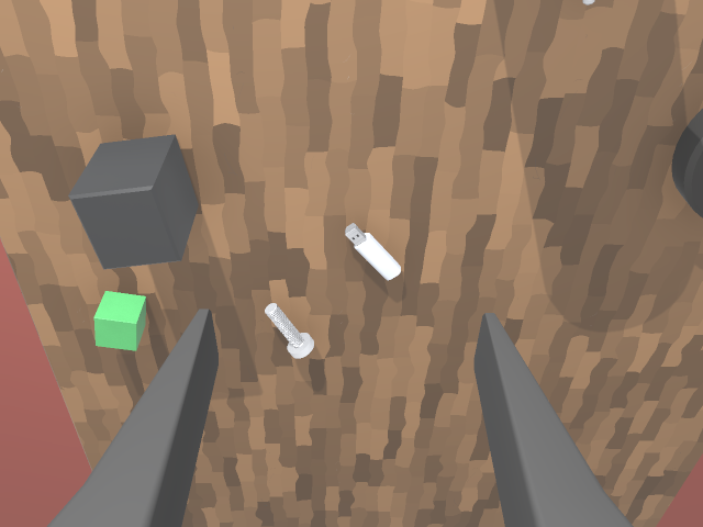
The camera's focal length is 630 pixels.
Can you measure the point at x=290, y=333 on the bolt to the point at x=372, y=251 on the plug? Somewhere around 3.5 in.
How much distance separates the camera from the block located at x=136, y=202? Depth: 12.4 in.
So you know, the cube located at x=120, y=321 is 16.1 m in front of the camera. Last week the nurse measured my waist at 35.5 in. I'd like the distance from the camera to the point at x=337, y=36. Depth: 12.7 in.
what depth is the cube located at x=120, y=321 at About 16.1 in, going by the photo. Is 16.1 m a typo?
